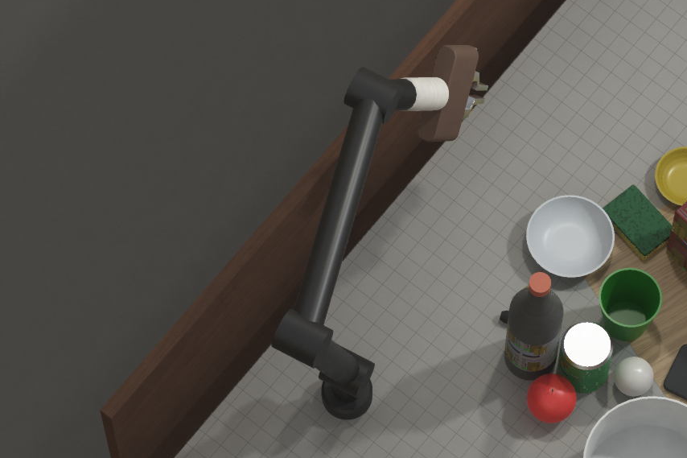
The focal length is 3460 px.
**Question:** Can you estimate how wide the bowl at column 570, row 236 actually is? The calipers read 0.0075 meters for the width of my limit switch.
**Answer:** around 0.13 meters

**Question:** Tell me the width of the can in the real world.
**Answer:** around 0.07 meters

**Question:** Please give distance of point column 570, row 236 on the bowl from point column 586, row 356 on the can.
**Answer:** around 0.25 meters

